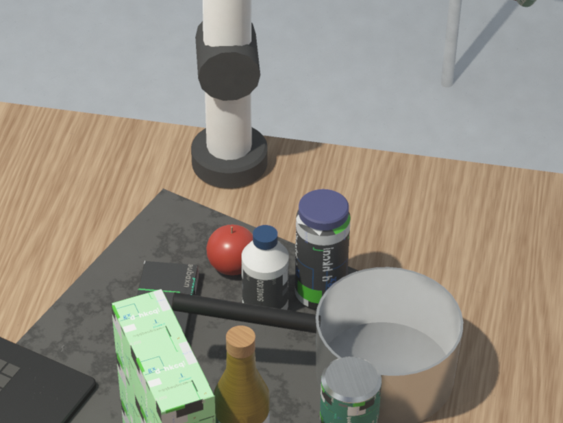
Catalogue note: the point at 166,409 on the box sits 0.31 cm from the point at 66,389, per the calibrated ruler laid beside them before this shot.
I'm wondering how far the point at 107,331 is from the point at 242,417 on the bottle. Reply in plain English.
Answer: Just about 0.33 m.
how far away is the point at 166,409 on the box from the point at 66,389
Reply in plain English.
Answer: It looks closer to 0.31 m, so I'd double-check that 0.31 cm.
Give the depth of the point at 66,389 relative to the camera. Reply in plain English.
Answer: Somewhere near 1.86 m.
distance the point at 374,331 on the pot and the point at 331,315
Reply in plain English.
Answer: 0.07 m
